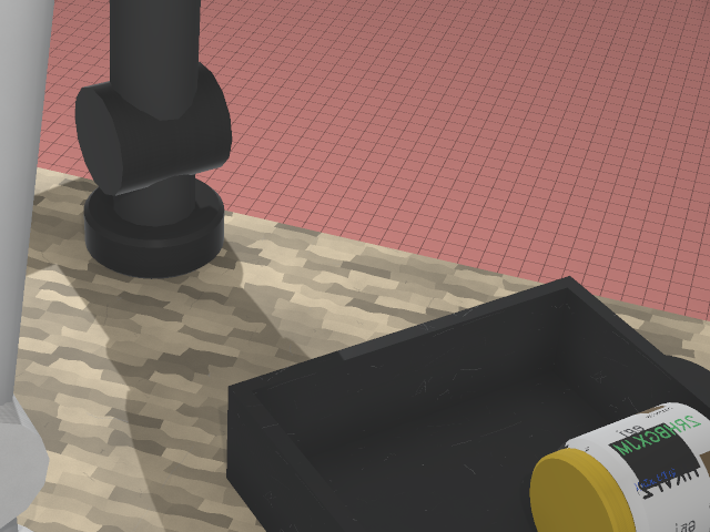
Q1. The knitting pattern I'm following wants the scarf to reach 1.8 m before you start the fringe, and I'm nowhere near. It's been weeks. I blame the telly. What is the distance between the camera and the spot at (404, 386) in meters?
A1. 0.95

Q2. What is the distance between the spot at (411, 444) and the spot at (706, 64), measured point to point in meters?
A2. 2.59

